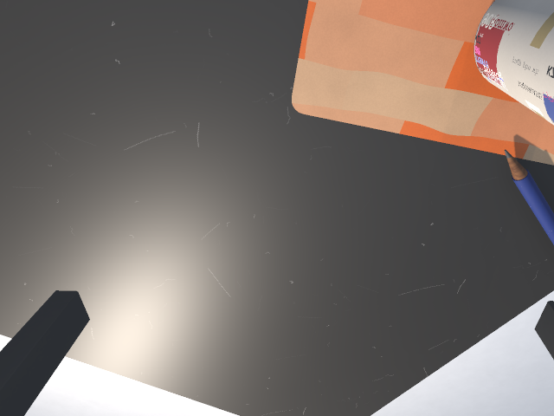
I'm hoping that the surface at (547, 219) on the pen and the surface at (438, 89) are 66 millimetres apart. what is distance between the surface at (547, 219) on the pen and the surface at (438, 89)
121 millimetres
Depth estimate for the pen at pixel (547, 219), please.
231 millimetres
